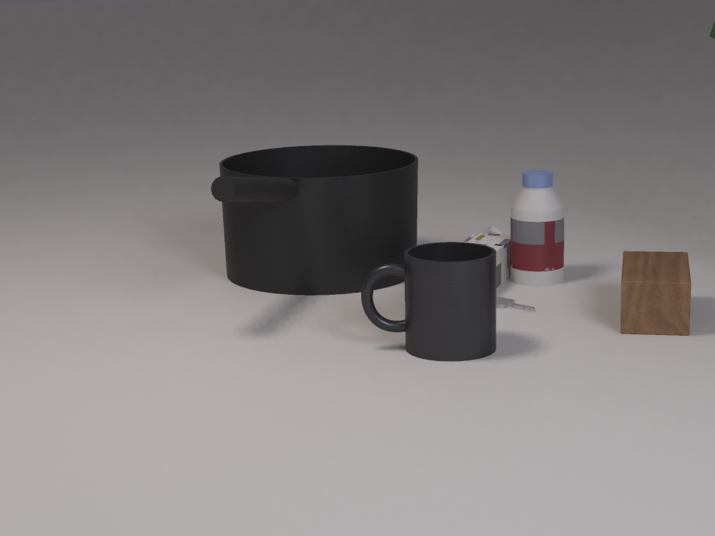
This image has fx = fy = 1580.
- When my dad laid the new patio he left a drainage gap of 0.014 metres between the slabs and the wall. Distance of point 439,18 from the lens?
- 4.78 metres
